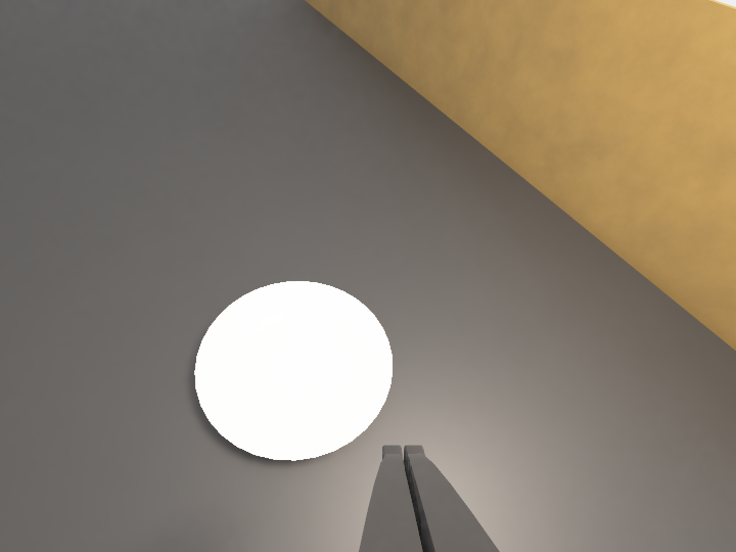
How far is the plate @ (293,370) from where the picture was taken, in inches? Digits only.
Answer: 13.1
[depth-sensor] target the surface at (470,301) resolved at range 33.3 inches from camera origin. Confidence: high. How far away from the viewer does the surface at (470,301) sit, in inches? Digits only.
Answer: 33.3
